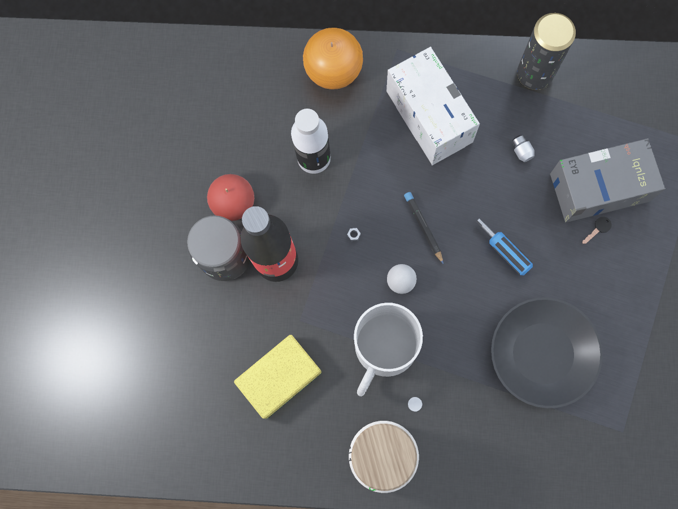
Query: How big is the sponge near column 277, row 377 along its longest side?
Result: Around 9.7 cm.
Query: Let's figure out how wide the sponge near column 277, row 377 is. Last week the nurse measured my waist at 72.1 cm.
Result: Around 6.5 cm.
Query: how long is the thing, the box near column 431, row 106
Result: Around 14.1 cm.
